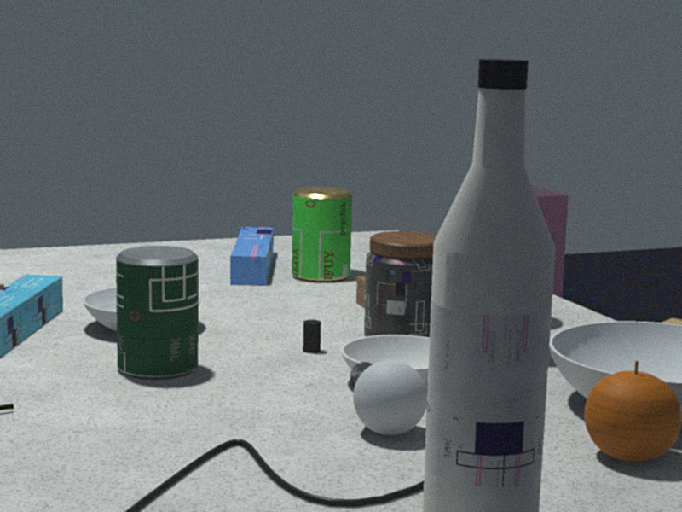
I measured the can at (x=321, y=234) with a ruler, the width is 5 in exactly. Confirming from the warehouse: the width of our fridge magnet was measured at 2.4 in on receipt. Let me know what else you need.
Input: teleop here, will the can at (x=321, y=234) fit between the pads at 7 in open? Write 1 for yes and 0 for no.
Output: 1
